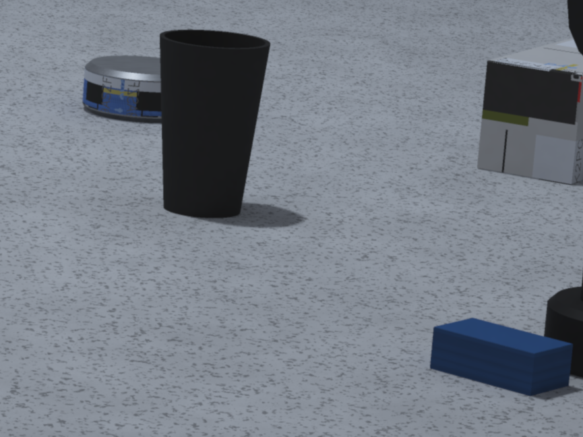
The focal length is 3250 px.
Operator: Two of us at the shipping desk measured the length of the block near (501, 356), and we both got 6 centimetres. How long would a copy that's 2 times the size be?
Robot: 12 centimetres
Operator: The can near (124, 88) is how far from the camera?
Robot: Around 187 centimetres
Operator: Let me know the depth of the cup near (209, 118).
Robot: Around 162 centimetres
